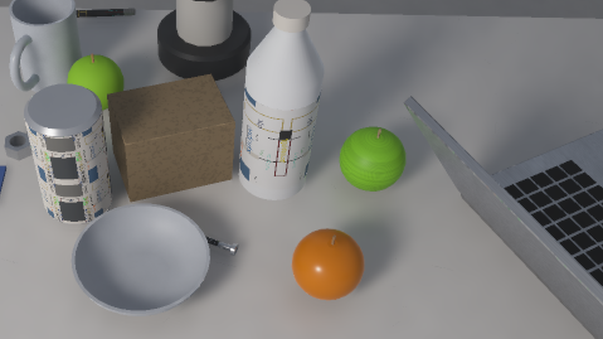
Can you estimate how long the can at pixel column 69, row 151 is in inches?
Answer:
5.1 in.
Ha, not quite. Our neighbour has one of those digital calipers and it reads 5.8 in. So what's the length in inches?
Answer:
5.8 in.
